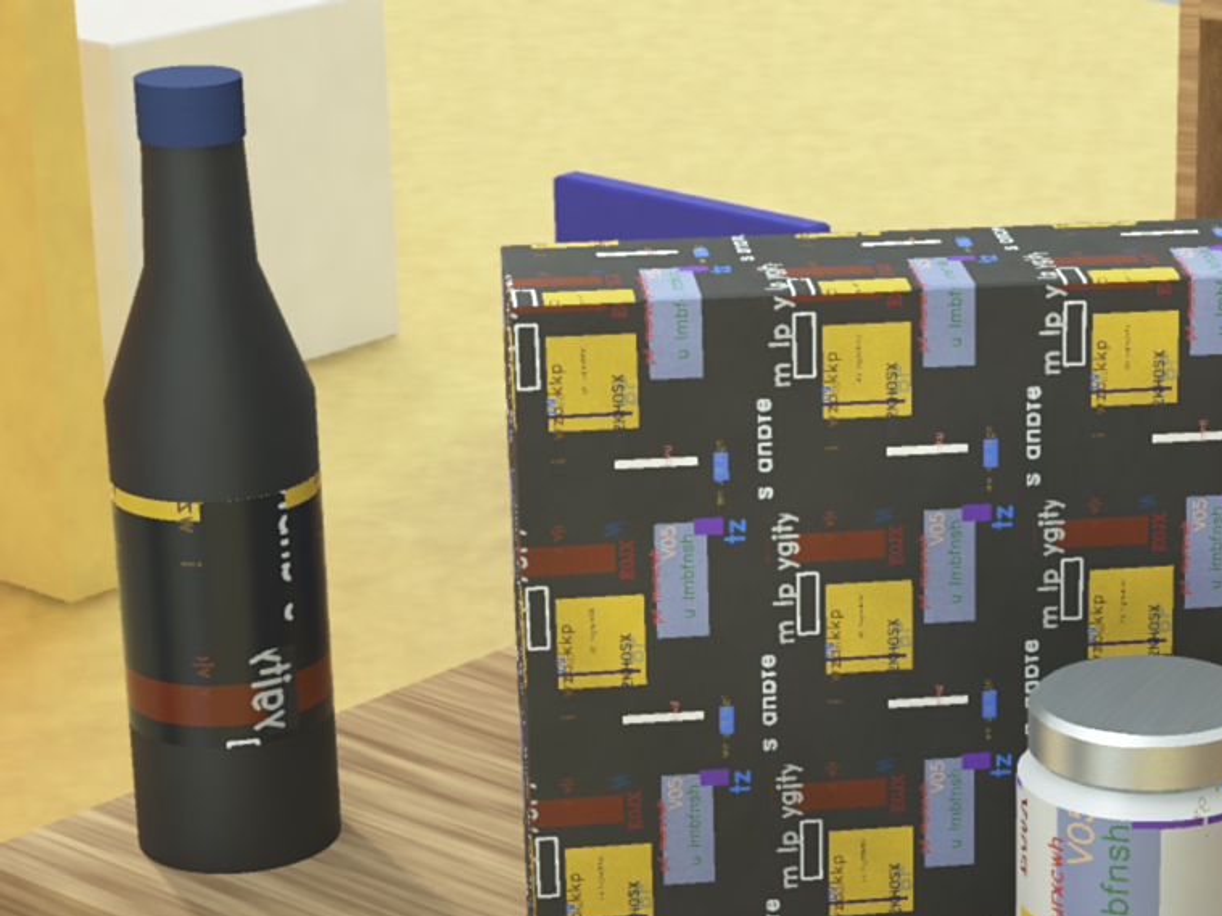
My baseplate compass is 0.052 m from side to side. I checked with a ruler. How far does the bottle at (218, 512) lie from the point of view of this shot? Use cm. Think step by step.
Actual size ~ 5.9 cm
Edge pixels: (110, 477), (319, 461)
Size in pixels = sqrt((319 - 110)**2 + (477 - 461)**2) = 210 px
Focal length ~ 3780 px
Distance = focal length * actual size / size in pixels = 3780 * 5.9 / 210 = 106.2 cm
